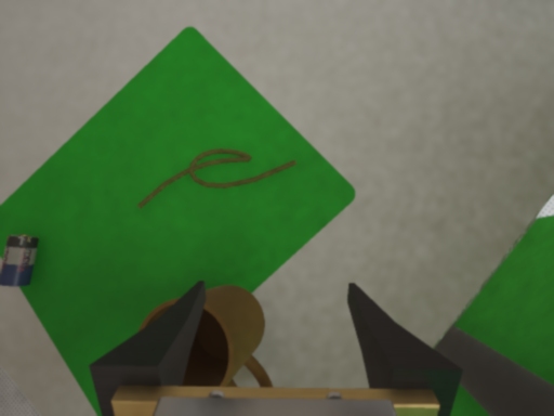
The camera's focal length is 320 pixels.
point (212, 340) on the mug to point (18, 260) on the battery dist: 21 cm
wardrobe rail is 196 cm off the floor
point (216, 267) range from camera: 31 cm
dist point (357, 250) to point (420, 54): 19 cm
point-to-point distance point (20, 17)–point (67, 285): 34 cm
